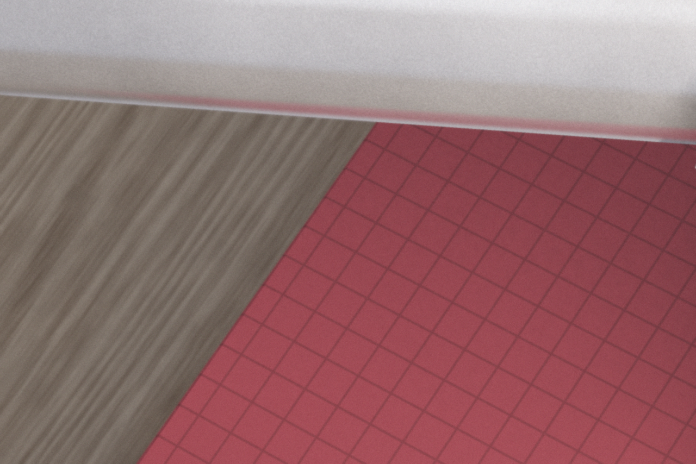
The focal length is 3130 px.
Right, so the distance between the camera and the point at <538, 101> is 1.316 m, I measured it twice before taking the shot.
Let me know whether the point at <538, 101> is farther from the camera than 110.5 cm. Yep
